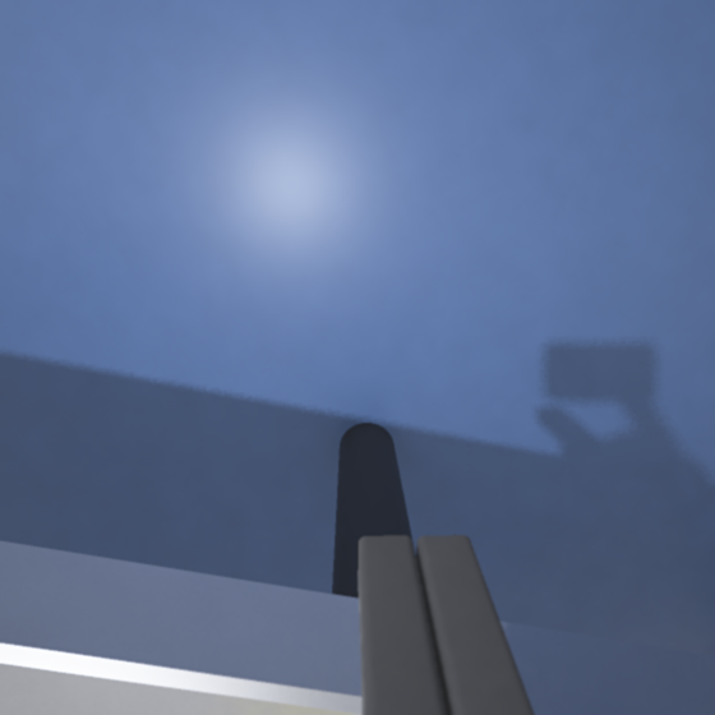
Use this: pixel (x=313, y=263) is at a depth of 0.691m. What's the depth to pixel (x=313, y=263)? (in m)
0.691m
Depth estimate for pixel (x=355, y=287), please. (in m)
About 0.701m
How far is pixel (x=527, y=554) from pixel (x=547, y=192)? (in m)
About 0.587m
